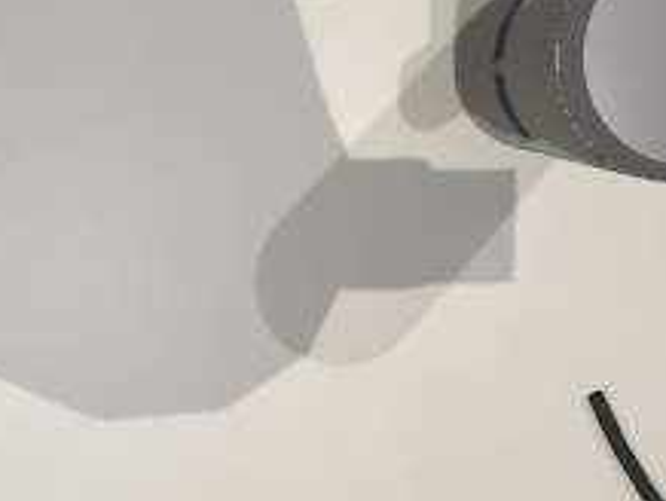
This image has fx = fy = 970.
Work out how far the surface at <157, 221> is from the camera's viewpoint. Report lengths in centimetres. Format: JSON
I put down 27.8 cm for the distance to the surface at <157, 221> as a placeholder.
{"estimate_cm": 32.7}
